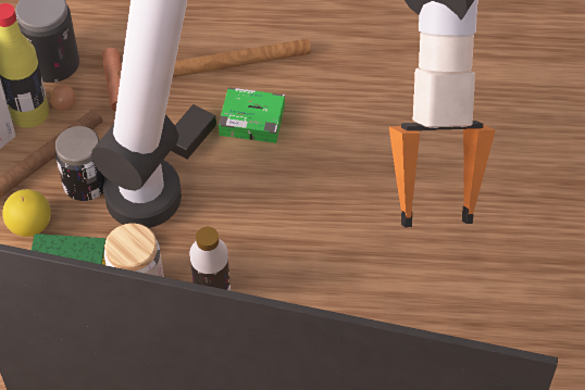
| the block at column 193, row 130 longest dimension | 0.08 m |
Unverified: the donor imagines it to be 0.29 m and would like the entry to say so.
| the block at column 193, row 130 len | 0.08 m |
